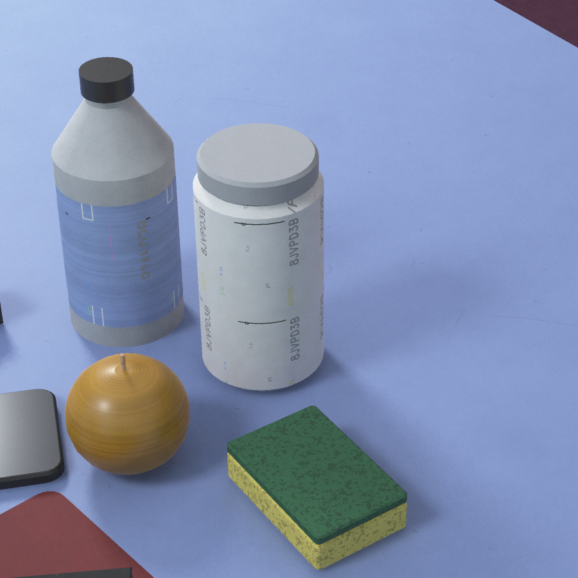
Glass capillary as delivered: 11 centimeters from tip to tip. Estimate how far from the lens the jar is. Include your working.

Real span ≈ 7.1 cm
Edges: (196, 257), (323, 257)
Span in the image = 323 − 196 = 127 px
Focal length ≈ 1590 px
Distance from the camera = focal length × real span / span in the image = 1590 × 7.1 / 127 = 88.9 cm
